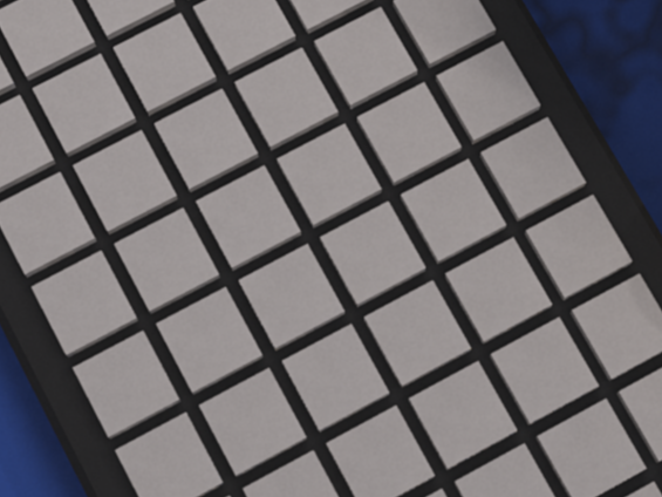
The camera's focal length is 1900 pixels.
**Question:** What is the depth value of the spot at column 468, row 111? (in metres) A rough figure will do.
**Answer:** The spot at column 468, row 111 sits about 0.4 m away.

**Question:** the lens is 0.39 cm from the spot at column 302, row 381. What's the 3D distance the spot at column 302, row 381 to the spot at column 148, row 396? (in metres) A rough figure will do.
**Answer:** 0.03 m

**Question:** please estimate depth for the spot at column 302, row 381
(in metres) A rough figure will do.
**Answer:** Roughly 0.39 m. The 0.39 cm figure must have the wrong number or unit.

